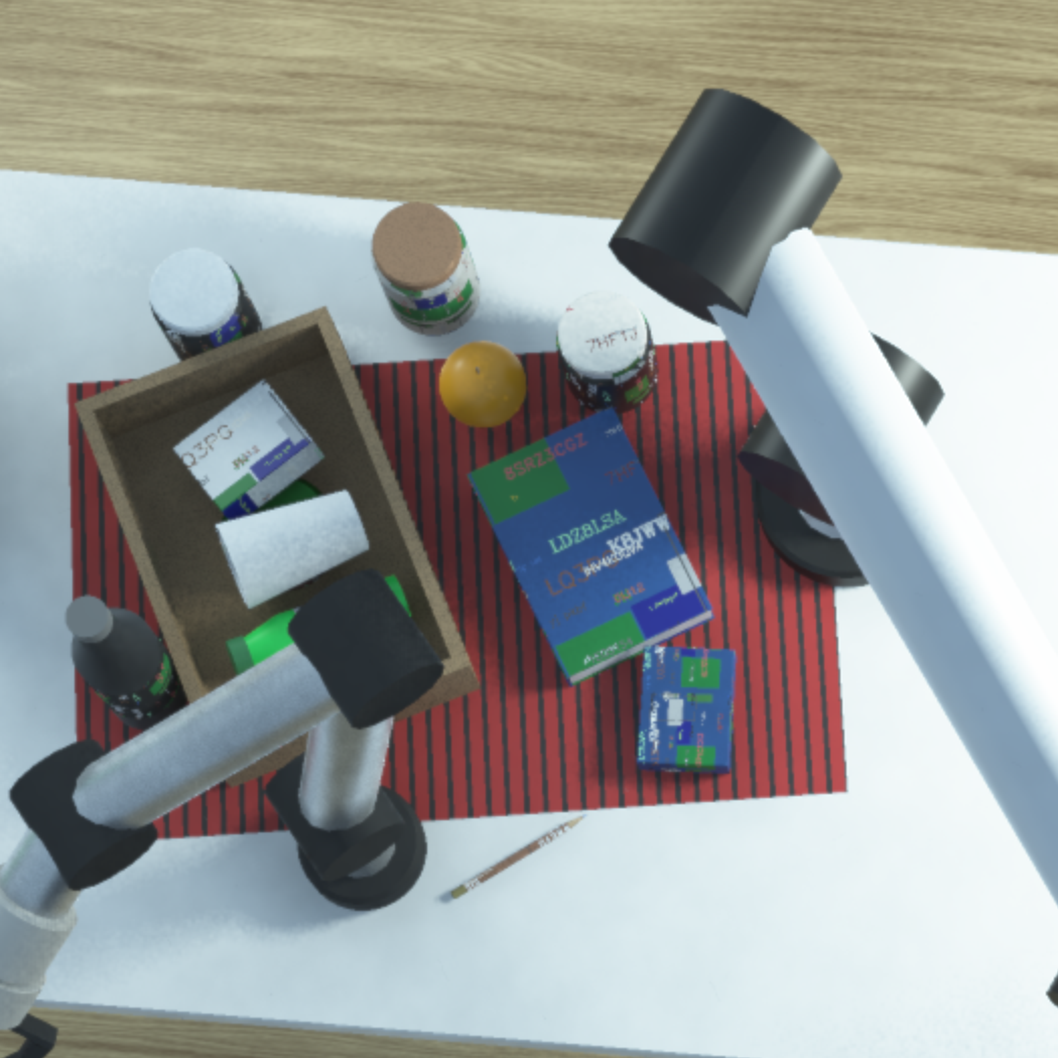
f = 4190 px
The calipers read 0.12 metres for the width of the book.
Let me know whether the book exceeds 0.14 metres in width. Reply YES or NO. NO
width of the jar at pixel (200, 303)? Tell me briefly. 0.07 metres
